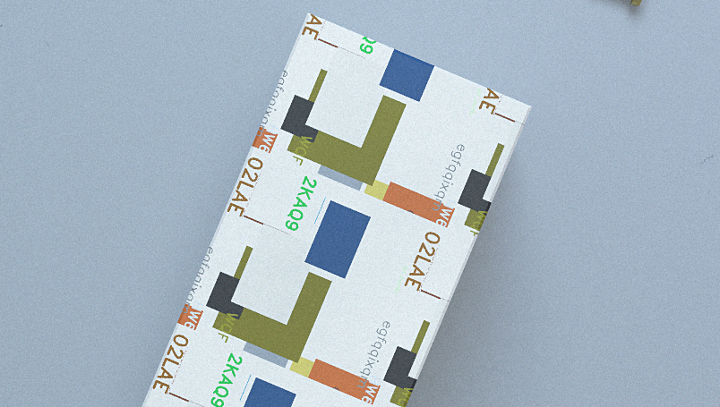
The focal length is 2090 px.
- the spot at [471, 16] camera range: 654 mm
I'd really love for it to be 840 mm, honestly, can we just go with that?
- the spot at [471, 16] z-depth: 654 mm
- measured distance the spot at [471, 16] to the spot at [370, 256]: 112 mm
